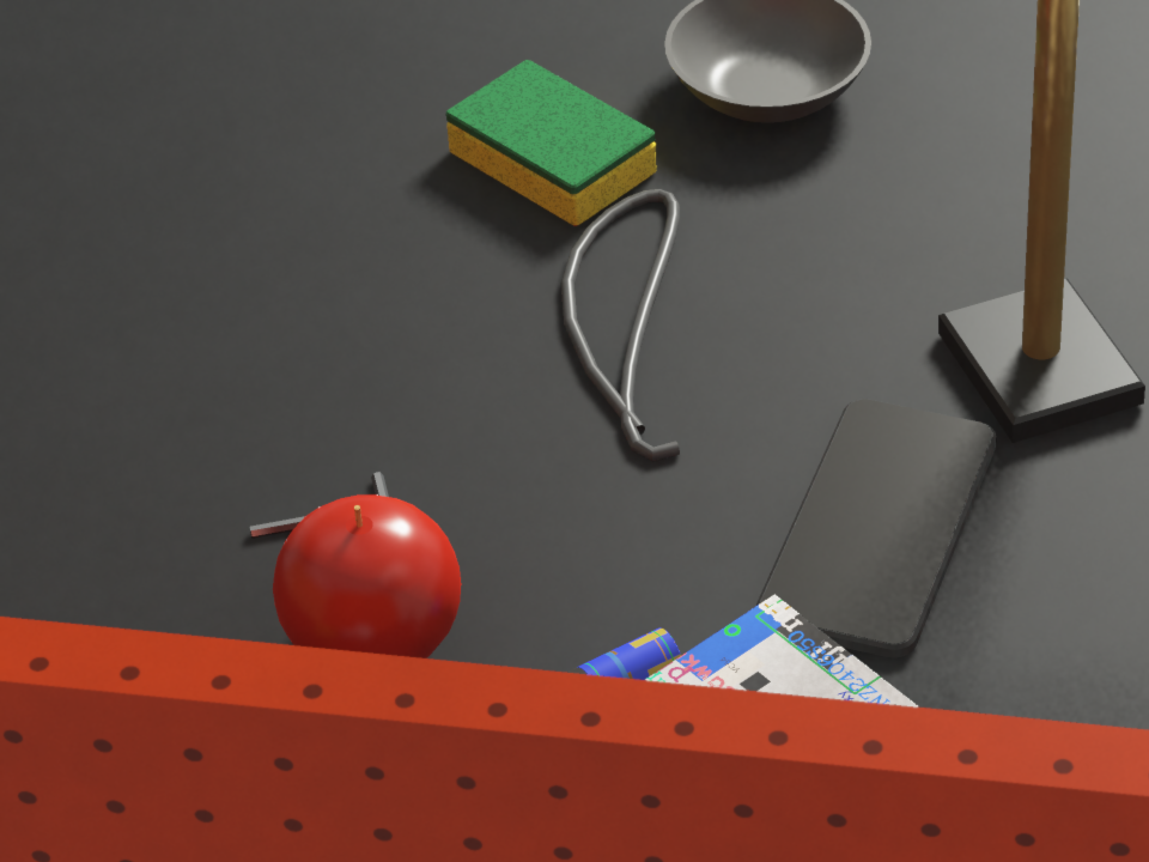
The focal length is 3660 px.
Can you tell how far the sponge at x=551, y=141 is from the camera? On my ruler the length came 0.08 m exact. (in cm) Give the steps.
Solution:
Actual span = 8.0 cm (from the question)
Edge pixels: (473, 94), (631, 188)
Apparent span = sqrt((631 - 473)^2 + (188 - 94)^2) = 184 px
Depth = focal length * actual span / apparent span = 3660 * 8.0 / 184 = 159.1 cm
